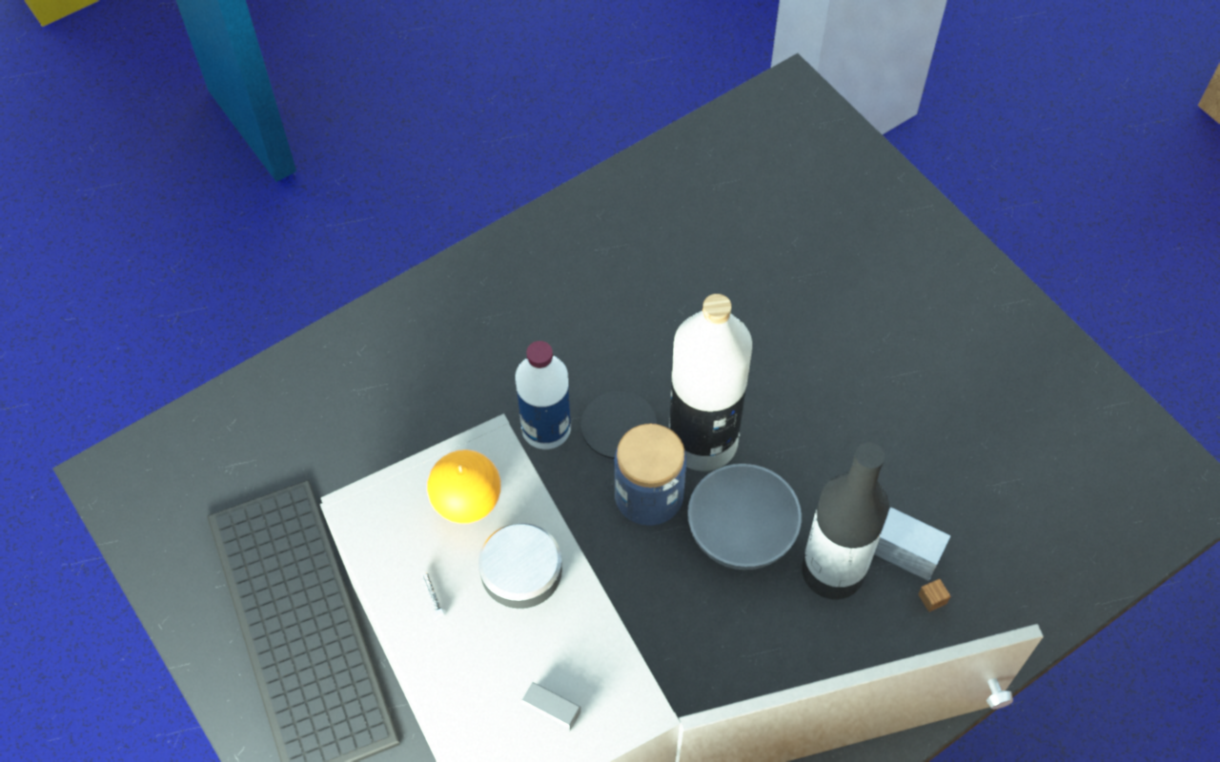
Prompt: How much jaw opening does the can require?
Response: roughly 8 cm

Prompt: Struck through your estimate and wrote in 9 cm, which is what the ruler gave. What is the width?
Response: 9 cm

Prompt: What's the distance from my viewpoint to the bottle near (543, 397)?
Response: roughly 187 cm

